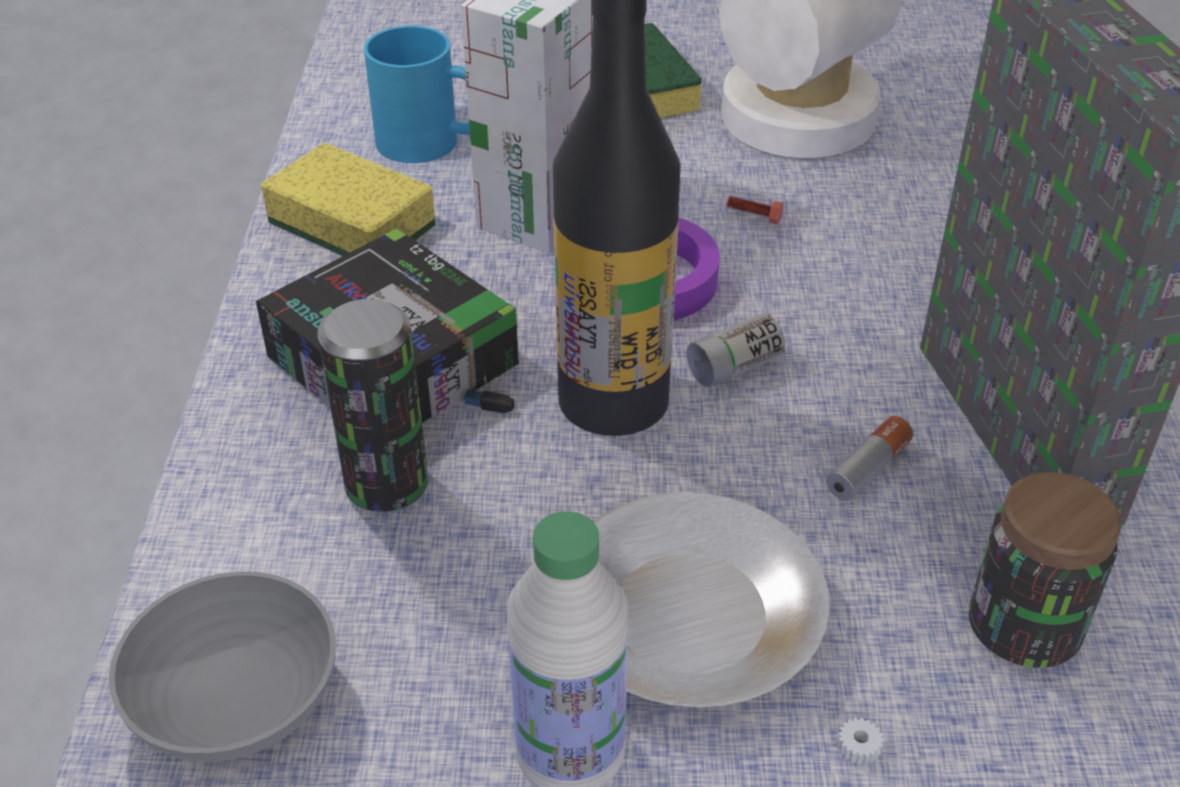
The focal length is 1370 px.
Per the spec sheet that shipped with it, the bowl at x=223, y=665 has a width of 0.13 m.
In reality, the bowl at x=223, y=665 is 0.13 m wide.
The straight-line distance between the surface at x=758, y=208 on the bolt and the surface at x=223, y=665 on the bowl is 0.61 m.
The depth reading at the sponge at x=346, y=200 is 1.15 m.
